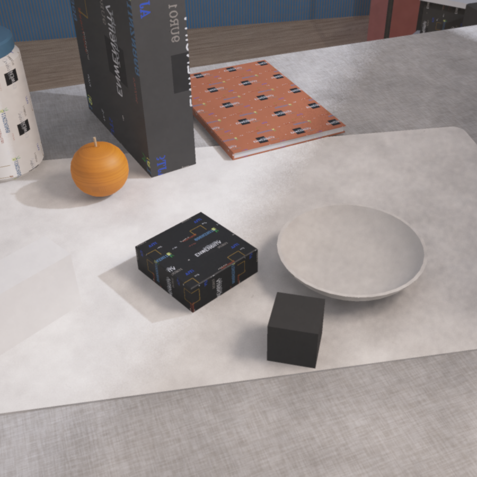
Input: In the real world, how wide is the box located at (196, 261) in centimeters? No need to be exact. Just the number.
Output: 8
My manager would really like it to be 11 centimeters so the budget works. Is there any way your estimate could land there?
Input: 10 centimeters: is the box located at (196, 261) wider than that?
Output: No.
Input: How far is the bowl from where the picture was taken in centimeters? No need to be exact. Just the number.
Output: 62
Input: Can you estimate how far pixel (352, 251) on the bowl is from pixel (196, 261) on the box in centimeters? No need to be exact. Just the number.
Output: 15
